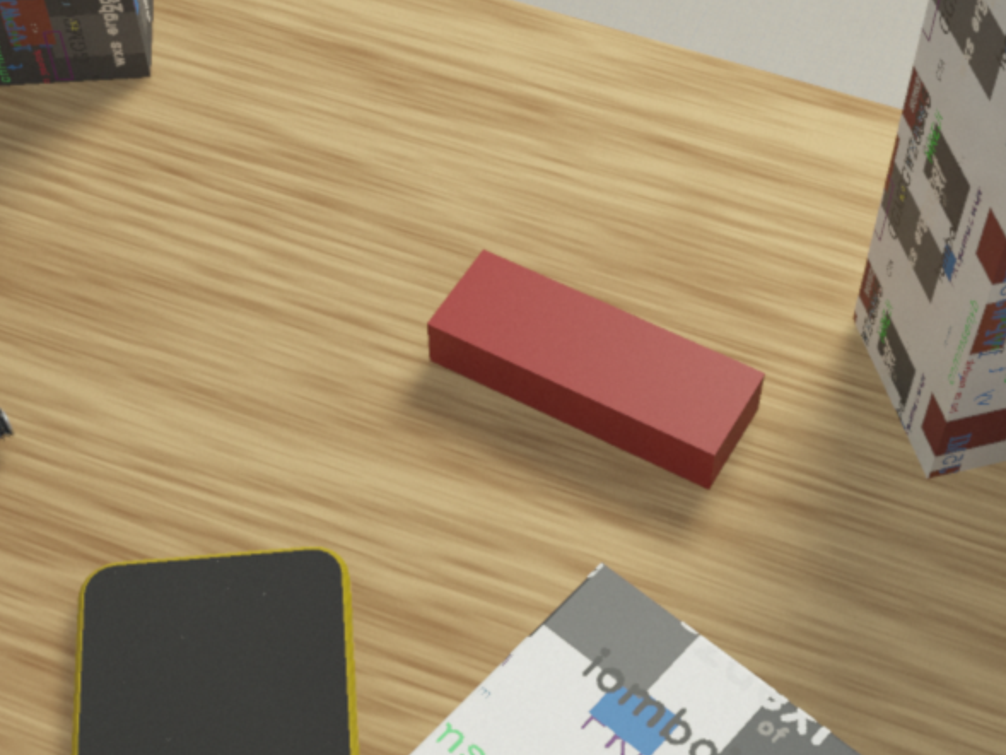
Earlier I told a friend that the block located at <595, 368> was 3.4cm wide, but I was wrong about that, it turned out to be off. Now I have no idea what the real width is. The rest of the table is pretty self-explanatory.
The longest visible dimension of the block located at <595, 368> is 10.1cm.
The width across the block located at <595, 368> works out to 3.9cm.
